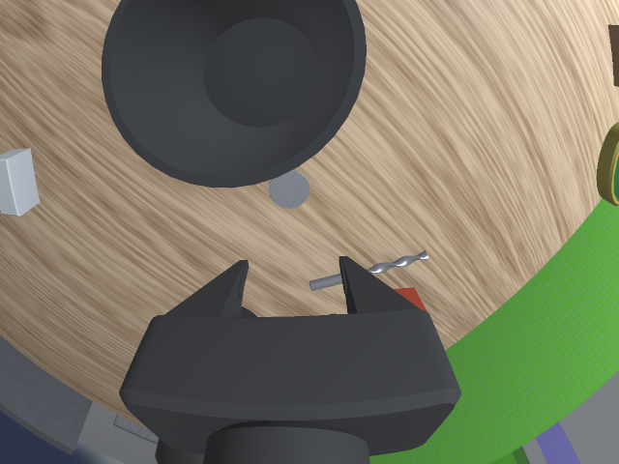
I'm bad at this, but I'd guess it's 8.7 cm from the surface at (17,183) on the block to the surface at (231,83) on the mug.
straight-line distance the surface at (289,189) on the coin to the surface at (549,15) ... 24.4 cm
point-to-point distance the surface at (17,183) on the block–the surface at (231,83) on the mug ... 17.8 cm
